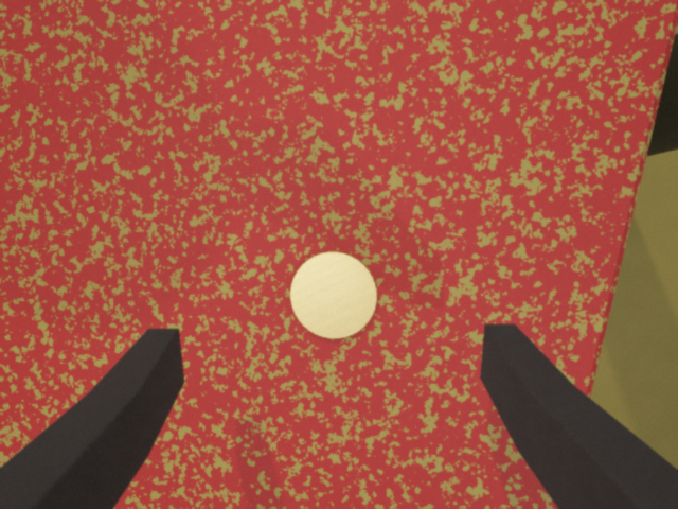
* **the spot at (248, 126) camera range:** 14.5 cm
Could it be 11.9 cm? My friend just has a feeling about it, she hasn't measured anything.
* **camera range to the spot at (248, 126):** 14.5 cm
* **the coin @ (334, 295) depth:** 14.3 cm
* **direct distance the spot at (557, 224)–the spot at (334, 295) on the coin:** 6 cm
